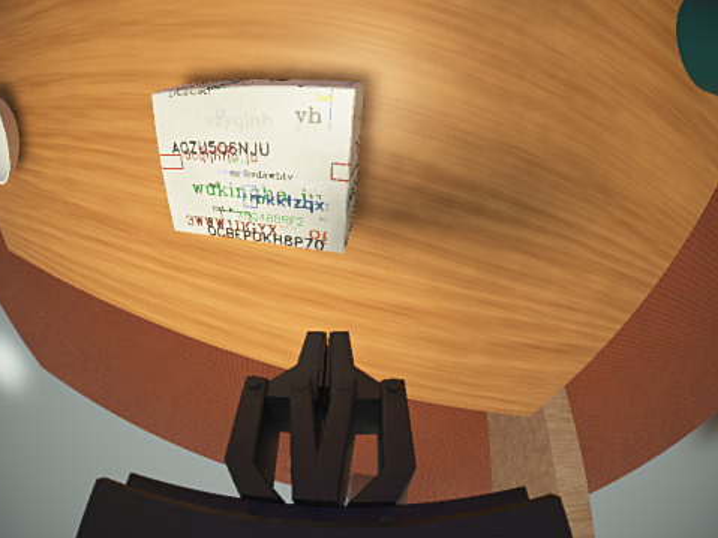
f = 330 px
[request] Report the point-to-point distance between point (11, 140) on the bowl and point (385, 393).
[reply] 14.2 inches
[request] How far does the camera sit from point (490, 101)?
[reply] 5.6 inches
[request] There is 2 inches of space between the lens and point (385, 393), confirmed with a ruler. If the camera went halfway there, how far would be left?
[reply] 1 inch
